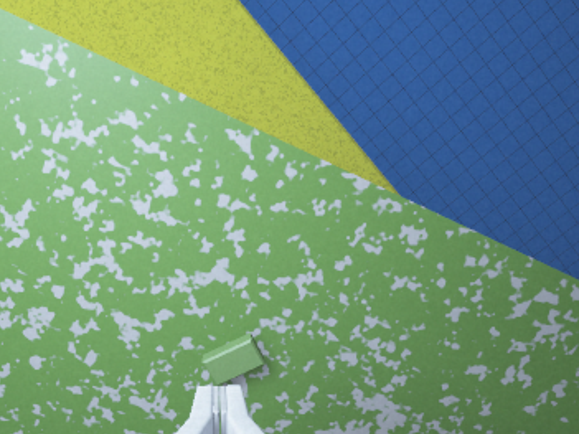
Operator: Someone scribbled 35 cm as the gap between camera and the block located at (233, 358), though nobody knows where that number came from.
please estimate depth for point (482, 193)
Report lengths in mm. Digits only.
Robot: 1173
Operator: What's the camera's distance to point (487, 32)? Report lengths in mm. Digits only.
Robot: 1084
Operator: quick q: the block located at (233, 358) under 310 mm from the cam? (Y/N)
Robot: Y
